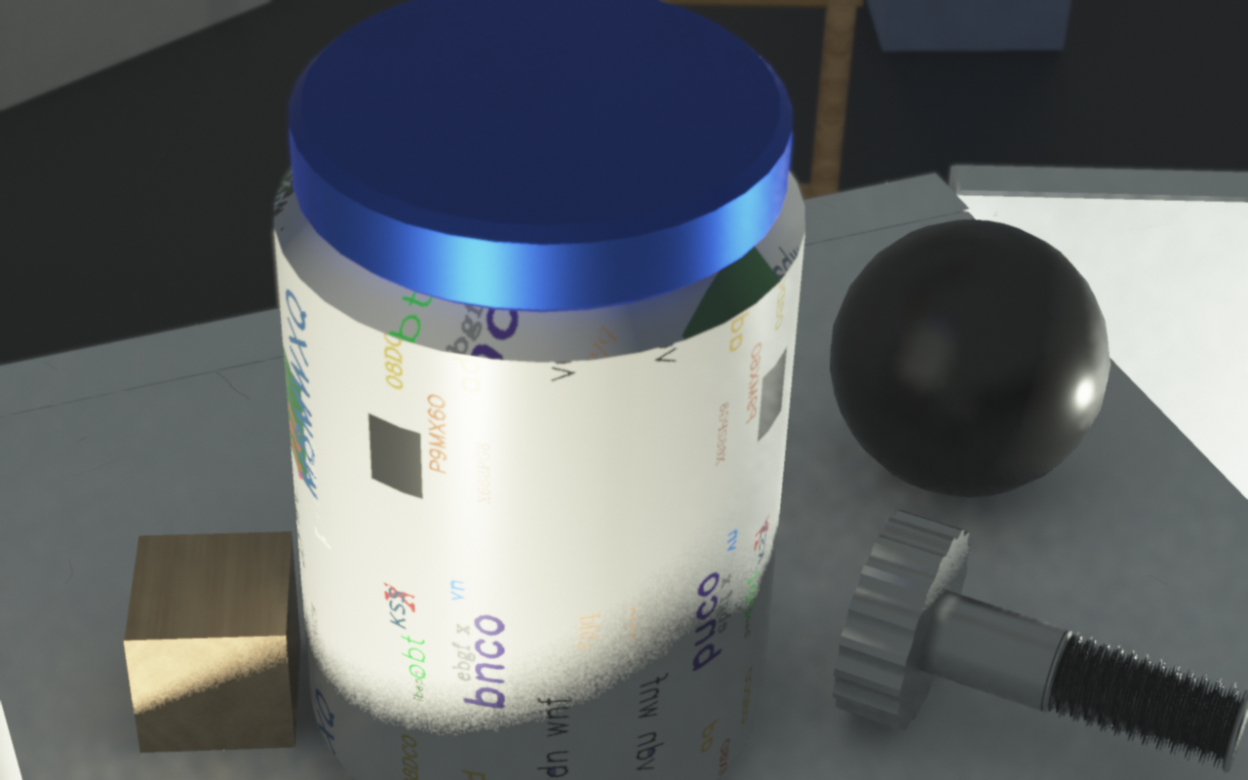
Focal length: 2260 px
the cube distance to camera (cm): 39
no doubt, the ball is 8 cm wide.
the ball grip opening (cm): 8
